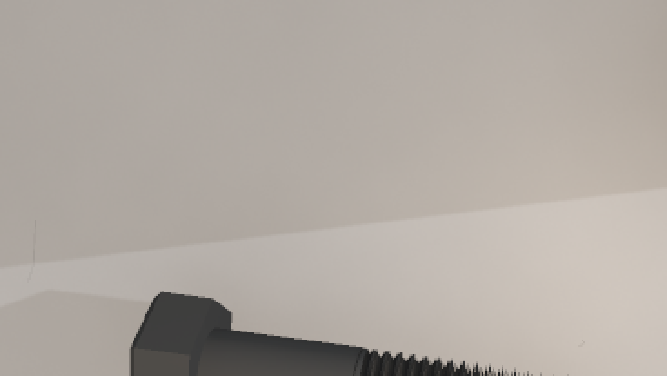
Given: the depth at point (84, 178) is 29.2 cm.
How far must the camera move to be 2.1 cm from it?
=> 27.1 cm
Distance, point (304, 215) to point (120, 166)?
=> 4.9 cm
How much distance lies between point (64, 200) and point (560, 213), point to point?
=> 12.8 cm
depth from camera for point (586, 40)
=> 25.5 cm
